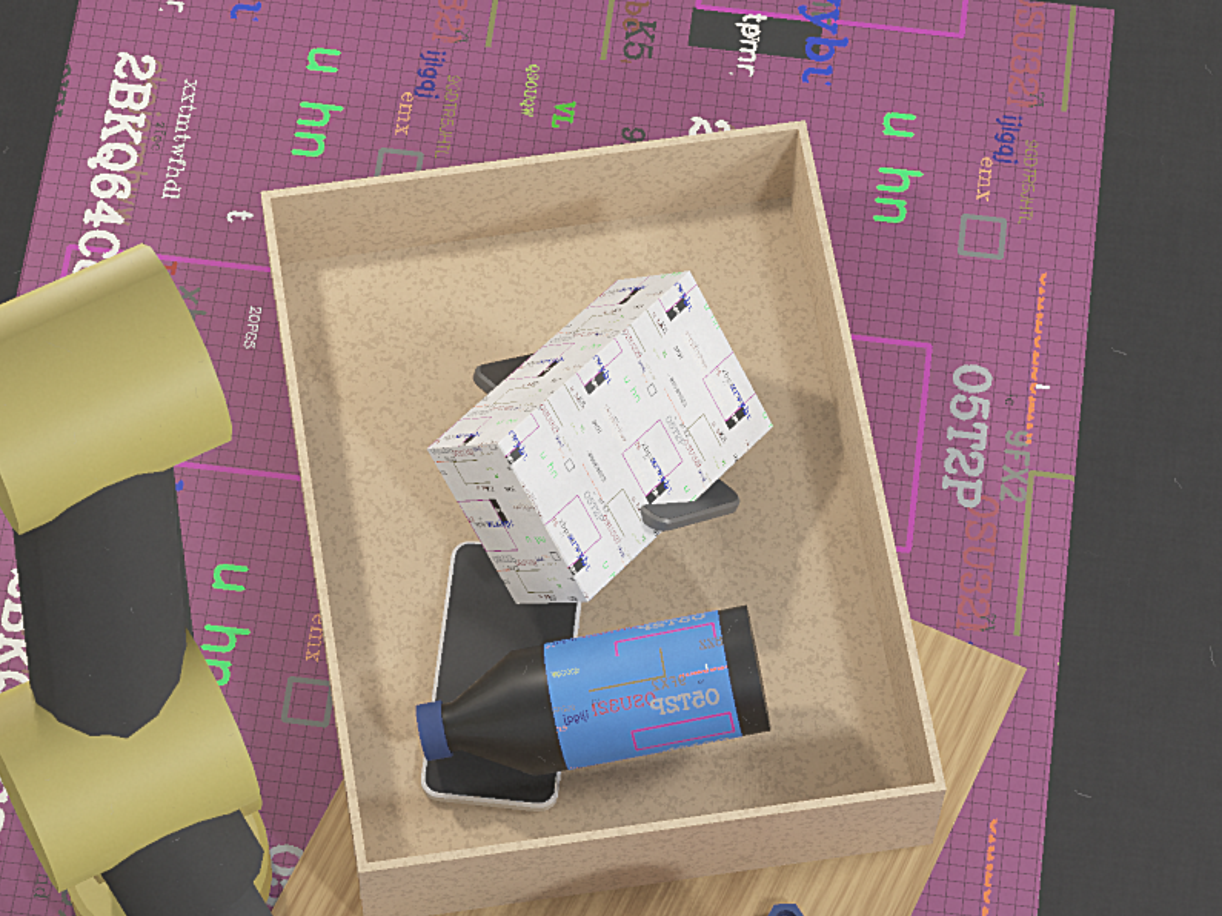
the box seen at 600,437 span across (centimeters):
10
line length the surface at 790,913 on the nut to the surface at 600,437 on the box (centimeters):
27
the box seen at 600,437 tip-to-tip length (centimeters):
17
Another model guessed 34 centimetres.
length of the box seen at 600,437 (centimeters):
17
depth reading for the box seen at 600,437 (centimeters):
201
